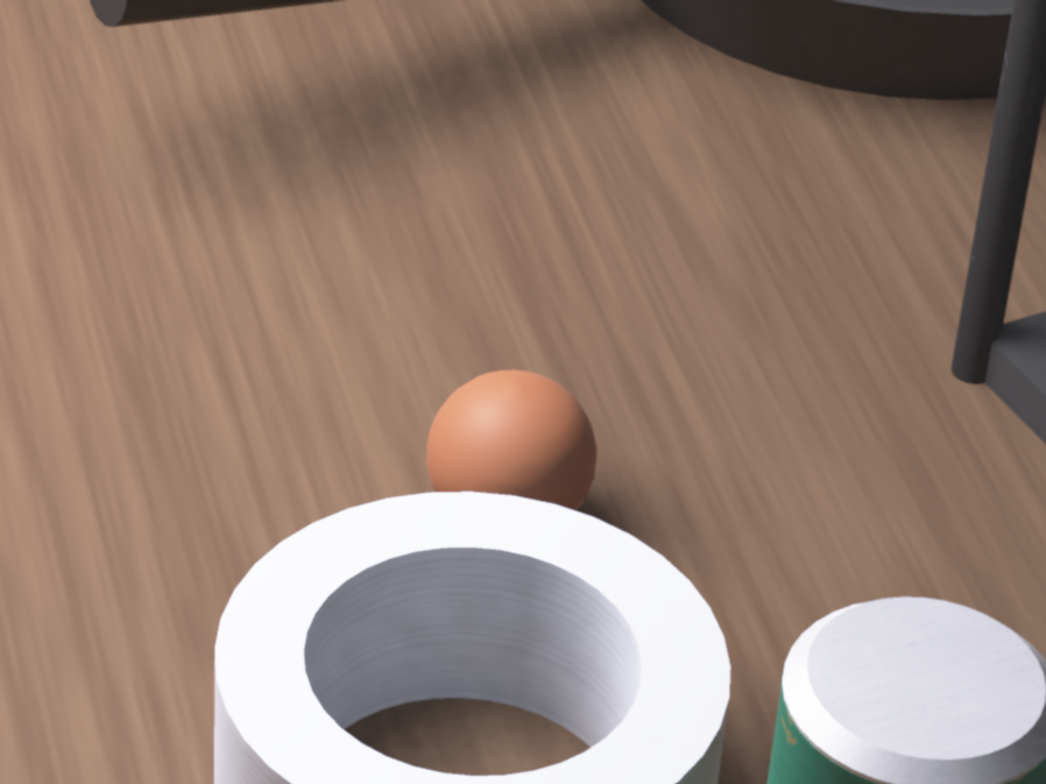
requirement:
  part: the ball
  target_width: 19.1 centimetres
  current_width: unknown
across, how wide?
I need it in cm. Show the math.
Distance from the camera: about 89.5 cm
Opposite edges: (432, 425), (596, 447)
Span in pixels = sqrt((596 - 432)^2 + (447 - 425)^2) = 165 px
Focal length: about 3610 px
True span = distance from the camera * span in pixels / focal length = 89.5 * 165 / 3610 = 4.1 cm
